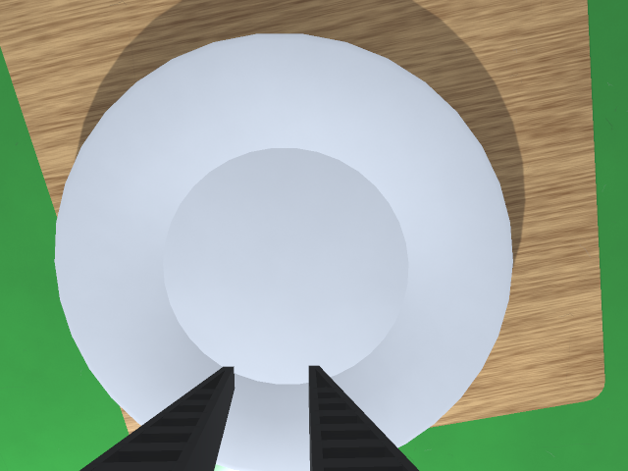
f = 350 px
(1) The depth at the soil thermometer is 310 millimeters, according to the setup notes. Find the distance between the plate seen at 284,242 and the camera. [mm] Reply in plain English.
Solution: Roughly 202 millimeters.
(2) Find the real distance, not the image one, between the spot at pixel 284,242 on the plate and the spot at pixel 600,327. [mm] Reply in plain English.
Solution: Estimated: 201 millimeters.
